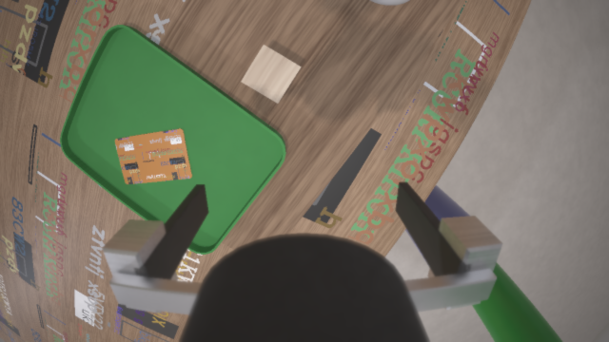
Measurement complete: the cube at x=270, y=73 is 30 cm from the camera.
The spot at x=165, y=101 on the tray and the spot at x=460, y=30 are 40.3 cm apart.
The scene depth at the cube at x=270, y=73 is 30 cm.
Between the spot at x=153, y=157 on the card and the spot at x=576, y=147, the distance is 218 cm.
